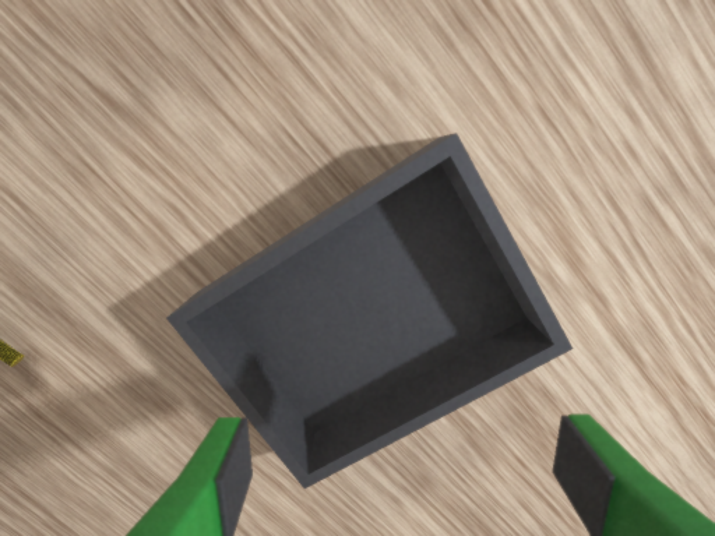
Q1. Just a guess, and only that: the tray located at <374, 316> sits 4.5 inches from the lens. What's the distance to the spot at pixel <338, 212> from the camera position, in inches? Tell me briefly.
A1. The spot at pixel <338, 212> sits about 4.9 inches away.

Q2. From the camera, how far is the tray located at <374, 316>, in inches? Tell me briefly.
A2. 6.3 inches or so.

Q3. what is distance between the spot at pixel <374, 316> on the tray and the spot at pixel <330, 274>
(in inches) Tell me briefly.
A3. roughly 1 inch

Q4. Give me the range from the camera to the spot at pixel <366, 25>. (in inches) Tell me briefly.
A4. That's 5.3 inches.

